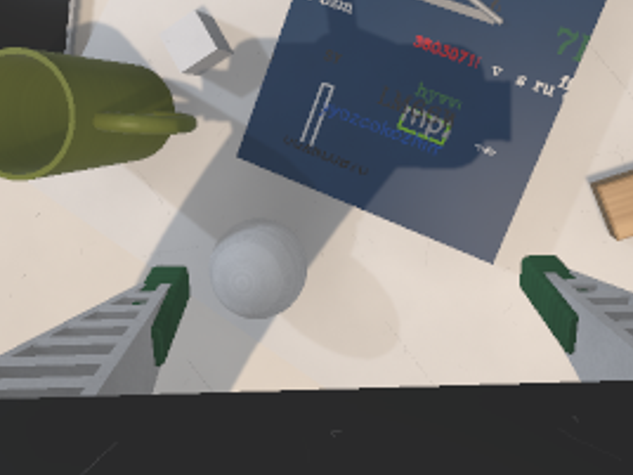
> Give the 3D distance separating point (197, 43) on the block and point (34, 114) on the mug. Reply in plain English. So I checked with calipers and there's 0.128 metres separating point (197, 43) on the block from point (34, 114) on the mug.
The answer is 0.128 metres.
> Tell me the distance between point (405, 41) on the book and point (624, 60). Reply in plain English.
It comes to 0.15 metres.
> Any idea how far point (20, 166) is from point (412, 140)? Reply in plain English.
I get 0.26 metres.
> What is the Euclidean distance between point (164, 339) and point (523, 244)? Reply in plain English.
Straight line: 0.312 metres.
